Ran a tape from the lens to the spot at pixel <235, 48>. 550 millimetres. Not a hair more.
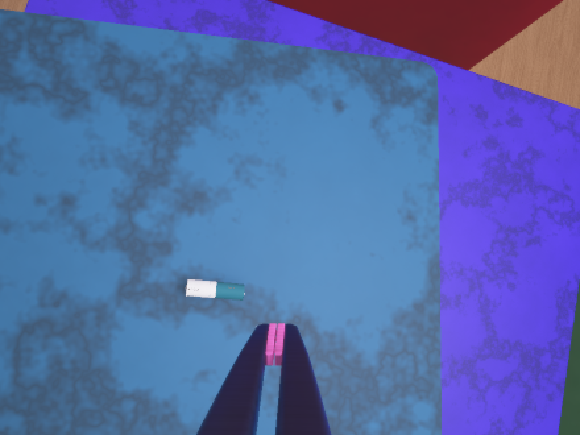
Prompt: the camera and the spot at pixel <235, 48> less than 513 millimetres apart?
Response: No.

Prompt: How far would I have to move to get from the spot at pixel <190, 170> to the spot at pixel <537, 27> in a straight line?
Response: 1584 millimetres.

